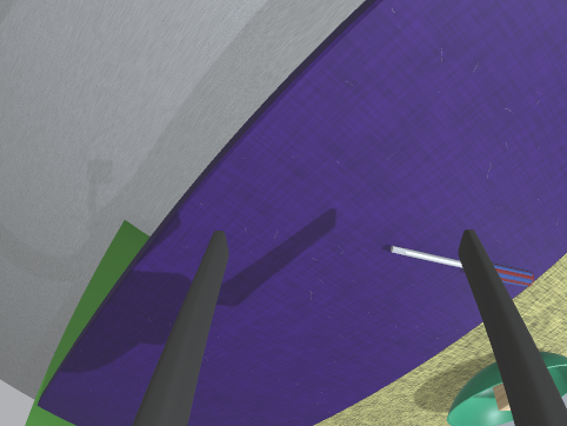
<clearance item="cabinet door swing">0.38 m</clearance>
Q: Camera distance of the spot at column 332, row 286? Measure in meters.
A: 0.284
